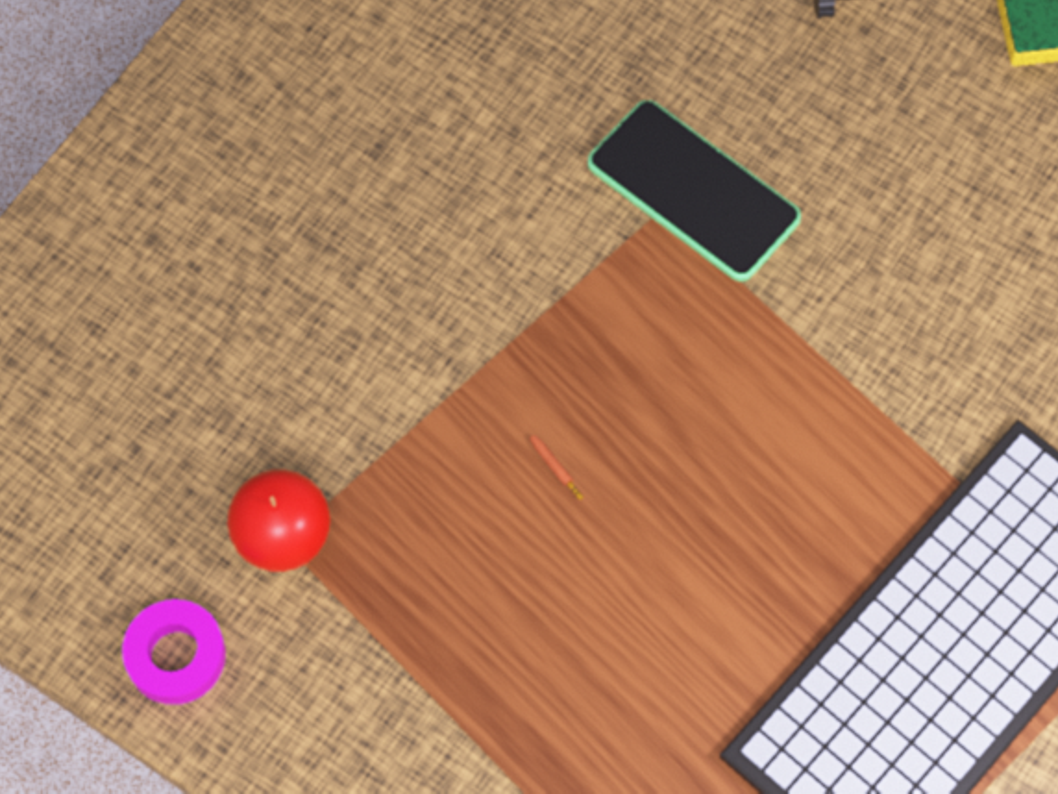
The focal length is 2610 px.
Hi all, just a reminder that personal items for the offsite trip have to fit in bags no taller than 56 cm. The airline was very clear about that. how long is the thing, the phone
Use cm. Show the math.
Distance ≈ 179.7 cm
Opposite edges: (614, 130), (774, 250)
Apparent size = √((774 - 614)² + (250 - 130)²) = 200 px
True size = distance × apparent size / focal length = 179.7 × 200 / 2610 = 13.8 cm
